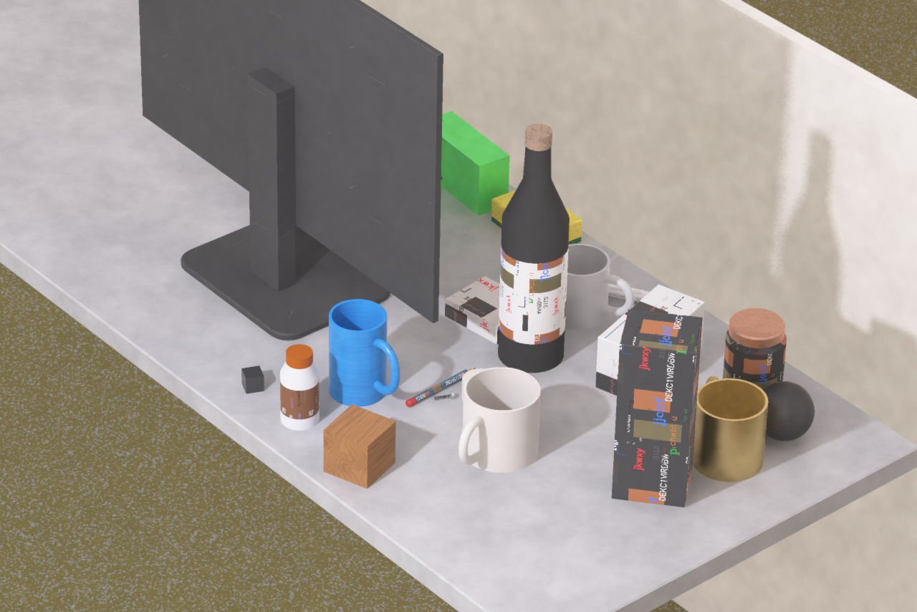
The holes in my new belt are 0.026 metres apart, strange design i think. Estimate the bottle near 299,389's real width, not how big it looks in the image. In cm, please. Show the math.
Distance ~ 409.8 cm
Opposite edges: (280, 387), (318, 387)
Apparent size = 318 - 280 = 38 px
Focal length ~ 3700 px
Real size = distance * apparent size / focal length = 409.8 * 38 / 3700 = 4.2 cm
